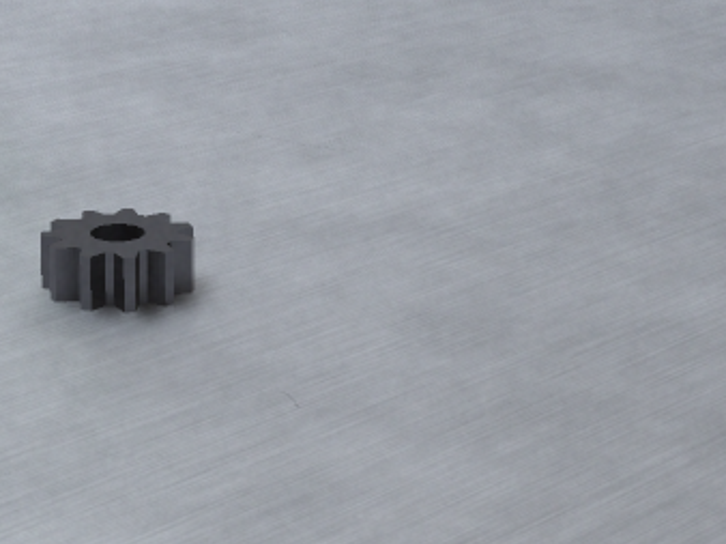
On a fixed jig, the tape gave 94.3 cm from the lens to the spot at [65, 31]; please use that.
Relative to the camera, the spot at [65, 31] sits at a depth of 94.3 cm.
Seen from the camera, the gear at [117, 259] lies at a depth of 64 cm.
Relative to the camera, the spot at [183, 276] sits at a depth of 65.5 cm.
